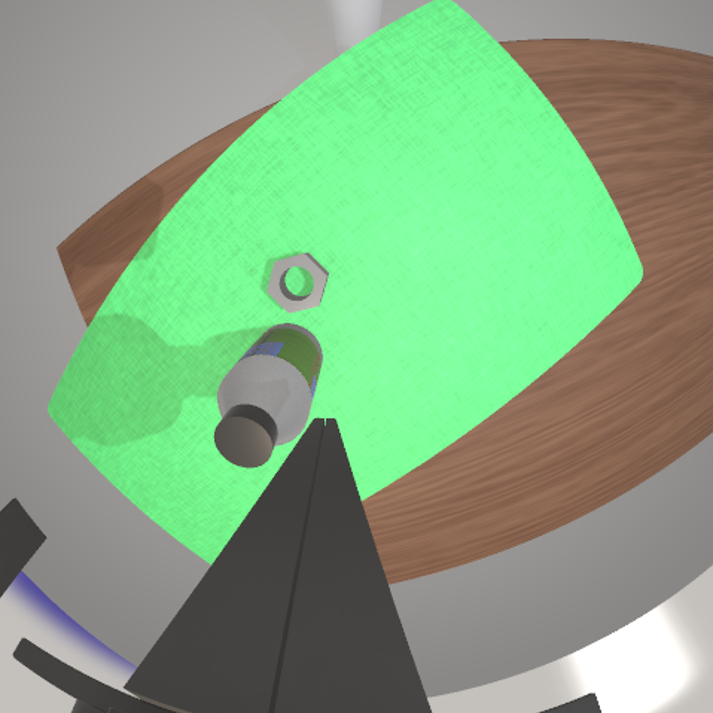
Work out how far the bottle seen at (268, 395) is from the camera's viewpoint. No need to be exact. Somewhere near 7 inches.
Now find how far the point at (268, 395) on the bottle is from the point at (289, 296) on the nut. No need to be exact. I'd say 4 inches.
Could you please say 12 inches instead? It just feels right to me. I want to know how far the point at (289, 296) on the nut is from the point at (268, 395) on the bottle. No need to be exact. That's roughly 4 inches.
